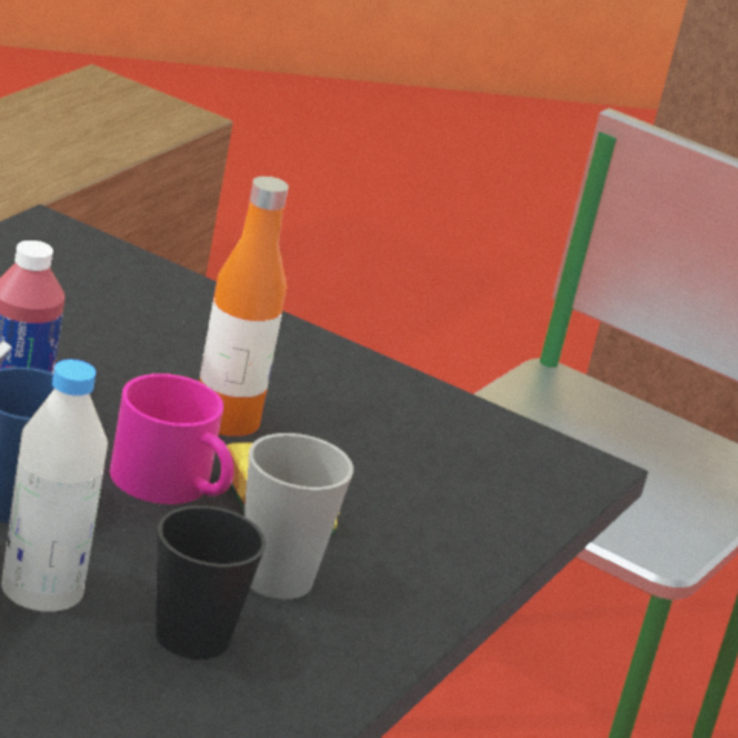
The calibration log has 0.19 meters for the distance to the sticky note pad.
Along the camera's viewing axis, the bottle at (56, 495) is 1.68 meters out.
